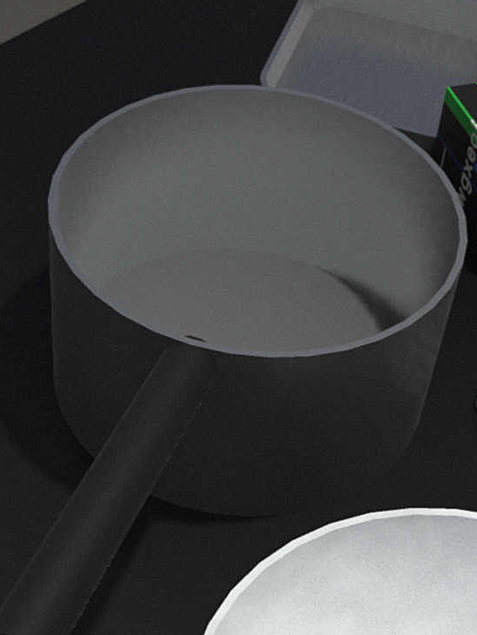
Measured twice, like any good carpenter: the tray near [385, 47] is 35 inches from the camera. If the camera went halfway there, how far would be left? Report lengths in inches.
17.5 inches
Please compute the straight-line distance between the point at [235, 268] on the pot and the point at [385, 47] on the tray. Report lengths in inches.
8 inches
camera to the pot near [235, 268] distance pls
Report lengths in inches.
29.5 inches
